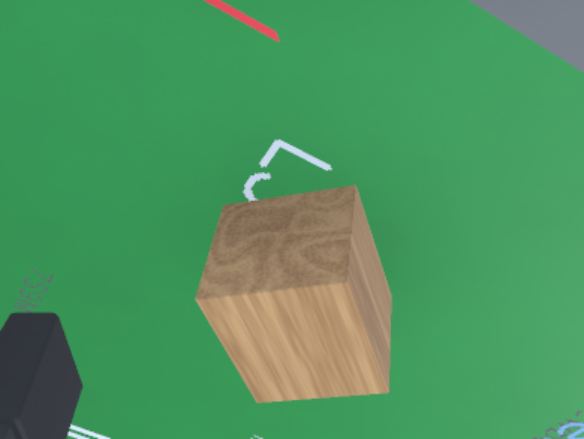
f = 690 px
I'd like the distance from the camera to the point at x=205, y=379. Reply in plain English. Roughly 279 mm.
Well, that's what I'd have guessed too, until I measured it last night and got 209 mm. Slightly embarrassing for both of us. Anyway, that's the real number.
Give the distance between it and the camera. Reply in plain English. 209 mm.
